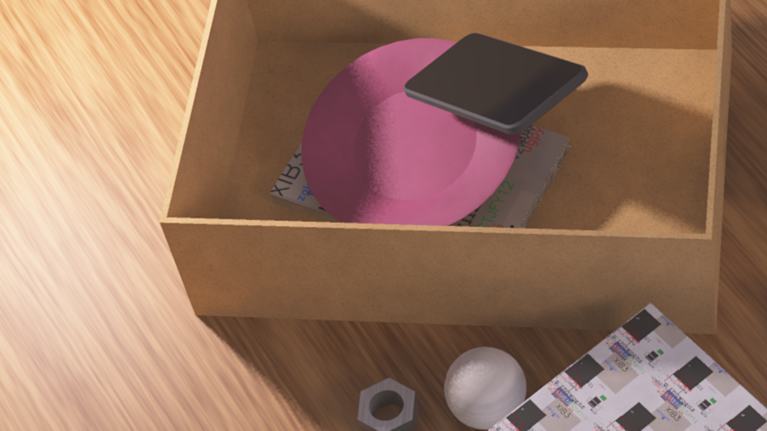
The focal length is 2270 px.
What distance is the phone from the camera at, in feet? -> 5.3
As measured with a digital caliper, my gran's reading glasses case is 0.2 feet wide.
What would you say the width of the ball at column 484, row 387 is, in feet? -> 0.2
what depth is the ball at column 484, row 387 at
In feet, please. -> 5
